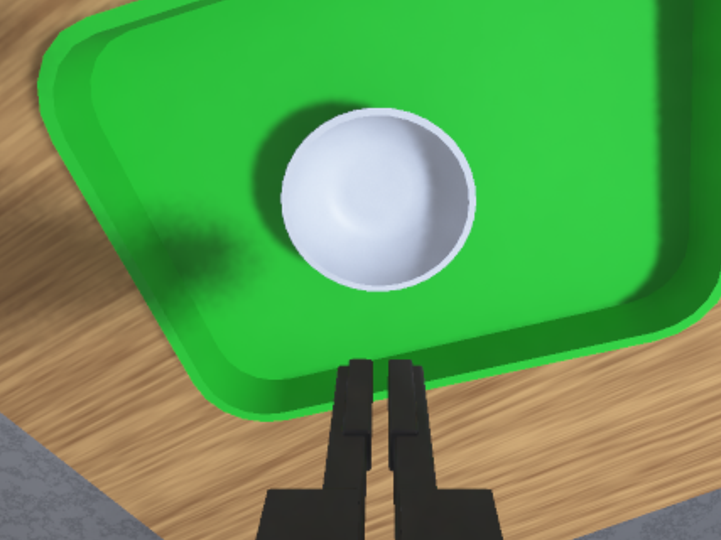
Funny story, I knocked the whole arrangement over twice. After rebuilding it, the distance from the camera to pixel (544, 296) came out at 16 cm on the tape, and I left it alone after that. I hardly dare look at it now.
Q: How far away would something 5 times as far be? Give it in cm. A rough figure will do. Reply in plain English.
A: It works out to 80 cm.
